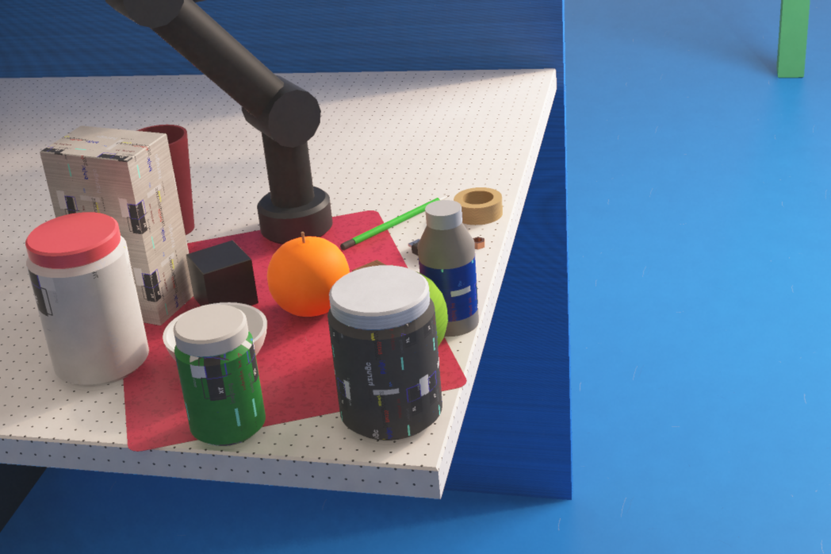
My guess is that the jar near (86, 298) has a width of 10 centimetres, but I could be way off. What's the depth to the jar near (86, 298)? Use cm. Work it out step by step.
True size: about 8.2 cm
Endpoints: (38, 311), (135, 287)
Size in the image = sqrt((135 - 38)^2 + (311 - 287)^2) = 100 px
Focal length: about 1230 px
Depth = focal length * true size / size in the image = 1230 * 8.2 / 100 = 100.9 cm
